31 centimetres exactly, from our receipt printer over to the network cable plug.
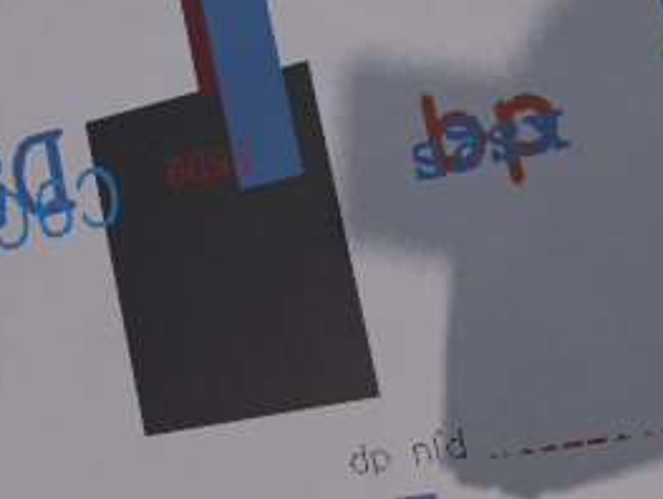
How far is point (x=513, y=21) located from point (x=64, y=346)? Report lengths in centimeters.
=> 8.9
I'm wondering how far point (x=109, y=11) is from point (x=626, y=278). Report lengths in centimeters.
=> 9.1
